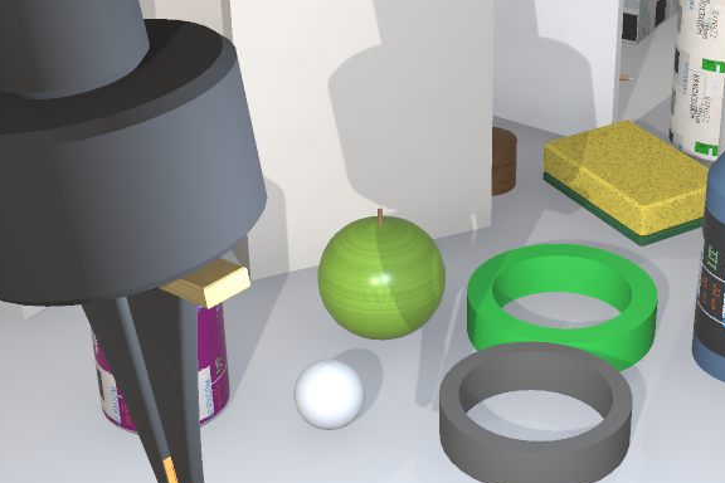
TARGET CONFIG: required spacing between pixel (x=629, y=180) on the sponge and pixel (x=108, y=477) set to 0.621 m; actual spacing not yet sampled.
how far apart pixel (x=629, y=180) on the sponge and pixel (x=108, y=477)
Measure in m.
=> 0.378 m
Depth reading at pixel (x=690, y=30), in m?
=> 1.007 m
